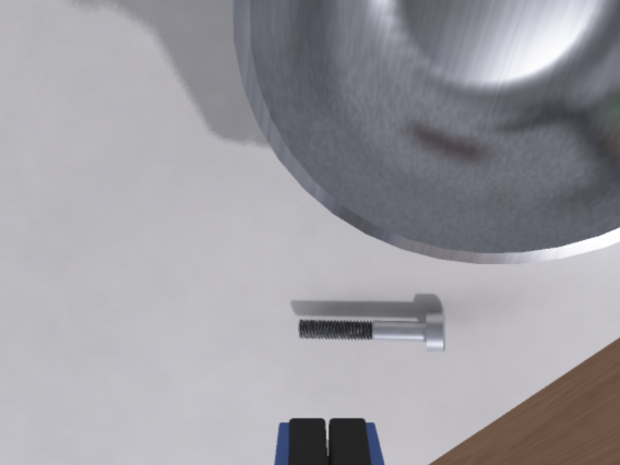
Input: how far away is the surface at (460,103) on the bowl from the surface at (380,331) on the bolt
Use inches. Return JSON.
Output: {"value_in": 2.8}
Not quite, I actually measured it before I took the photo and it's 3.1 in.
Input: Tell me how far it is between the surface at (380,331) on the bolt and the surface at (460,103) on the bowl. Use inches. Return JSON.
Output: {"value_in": 3.1}
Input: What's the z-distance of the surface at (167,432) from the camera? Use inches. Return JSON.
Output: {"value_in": 10.6}
